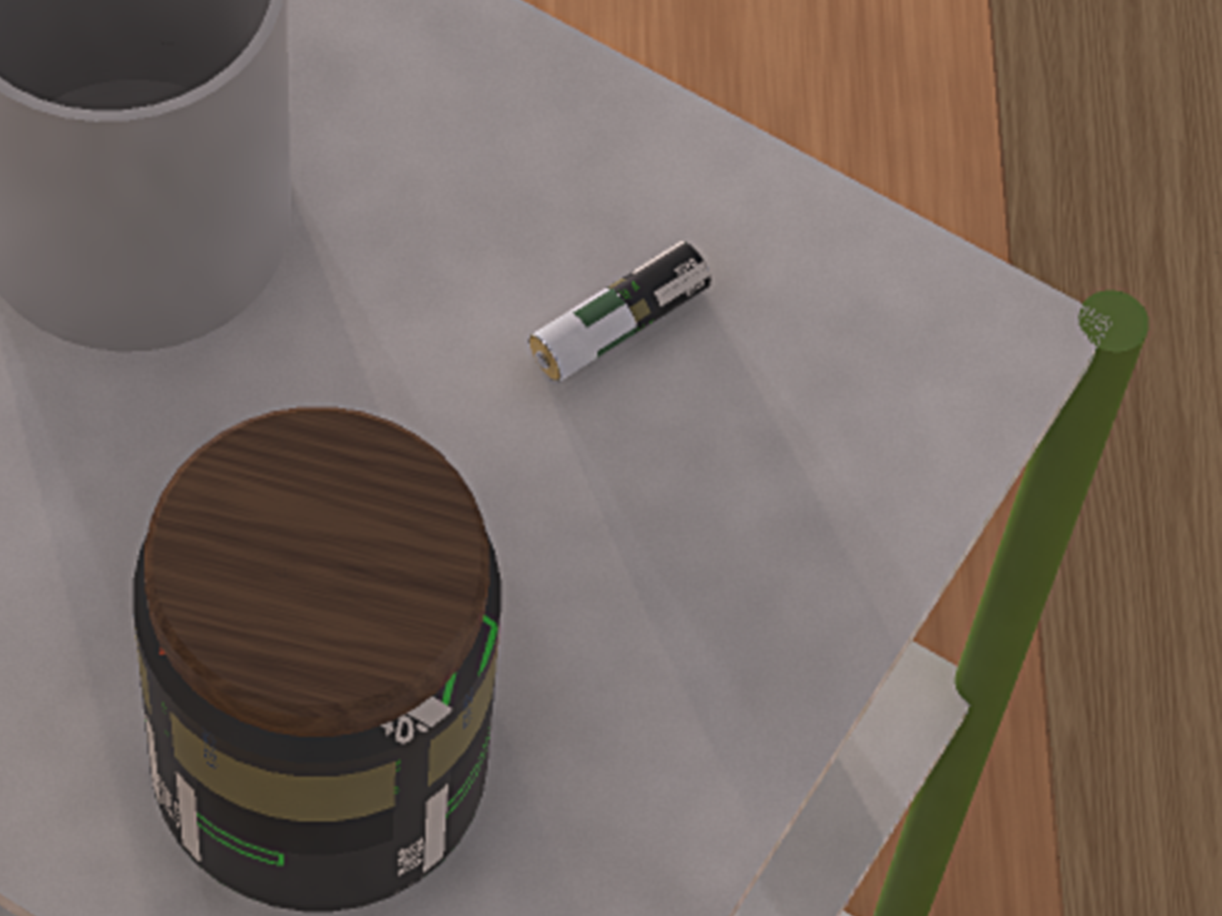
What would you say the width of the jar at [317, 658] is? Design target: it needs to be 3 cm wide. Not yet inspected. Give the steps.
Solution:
Depth ~ 87.5 cm
Opposite edges: (140, 658), (496, 658)
Apparent size = 496 - 140 = 356 px
Focal length ~ 3890 px
True size = depth * apparent size / focal length = 87.5 * 356 / 3890 = 8.0 cm
